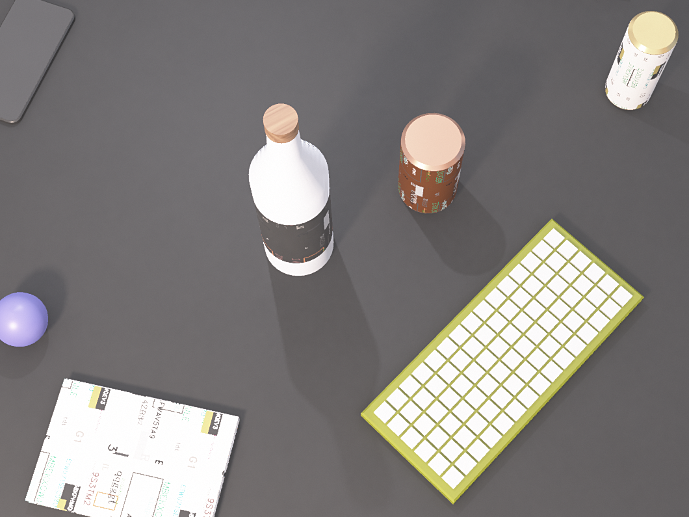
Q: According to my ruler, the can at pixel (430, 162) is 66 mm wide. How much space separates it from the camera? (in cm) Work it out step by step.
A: True size = 6.6 cm, as given
Opposite edges: (400, 158), (461, 167)
Size in the image = √((461 − 400)² + (167 − 158)²) = 62 px
Focal length ≈ 1160 px
Depth = focal length × true size ÷ size in the image = 1160 × 6.6 ÷ 62 = 123.5 cm
